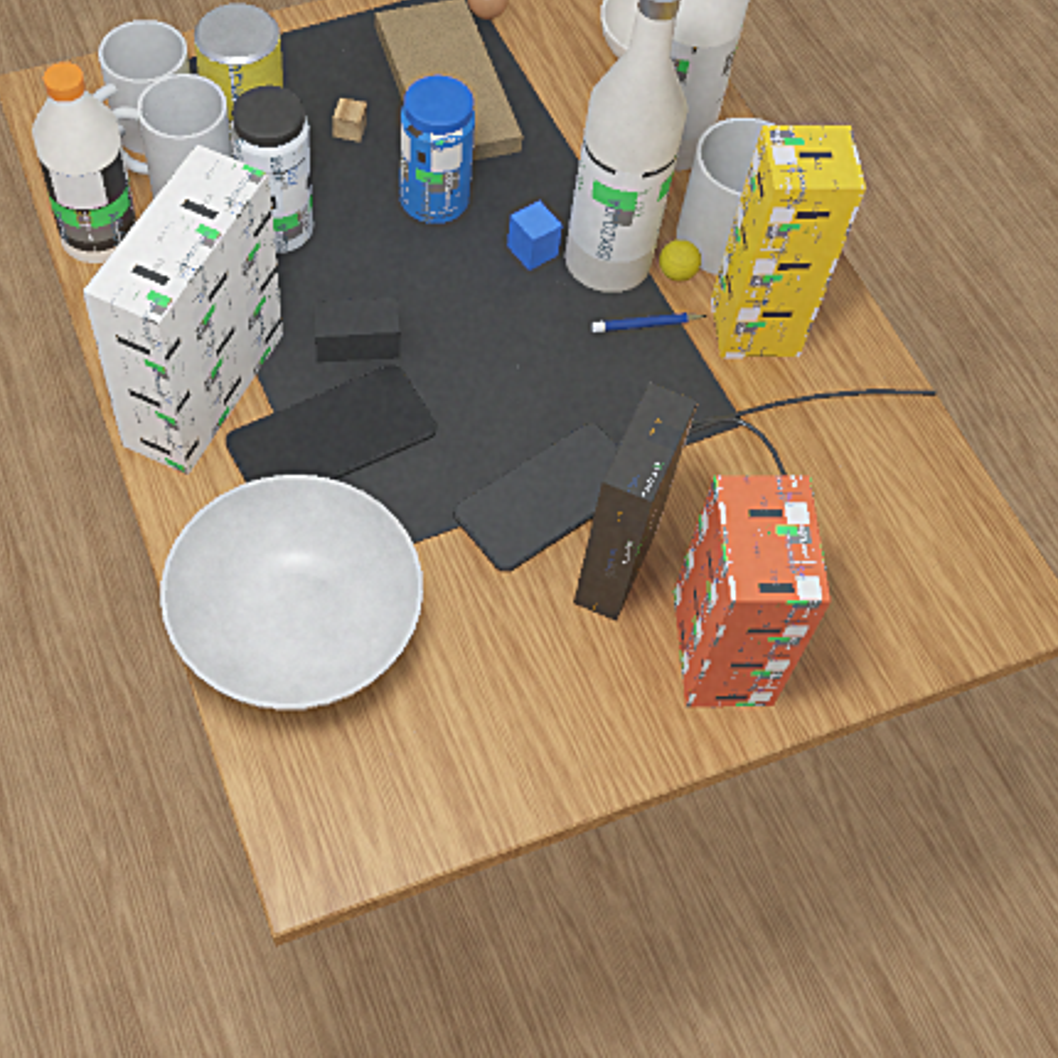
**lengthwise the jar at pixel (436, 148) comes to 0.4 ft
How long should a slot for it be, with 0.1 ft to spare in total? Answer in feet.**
0.5 ft

